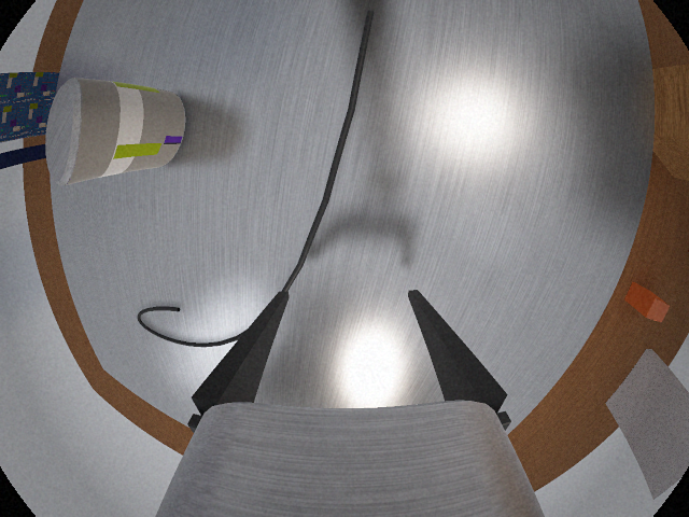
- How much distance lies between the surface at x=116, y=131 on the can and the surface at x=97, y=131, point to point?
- roughly 1.6 centimeters
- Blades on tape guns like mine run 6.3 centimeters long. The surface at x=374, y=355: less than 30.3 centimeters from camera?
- yep
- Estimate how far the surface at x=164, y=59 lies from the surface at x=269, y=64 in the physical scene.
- roughly 12.6 centimeters
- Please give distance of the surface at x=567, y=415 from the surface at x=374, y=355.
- roughly 249.2 centimeters
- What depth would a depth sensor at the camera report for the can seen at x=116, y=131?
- roughly 9.8 centimeters
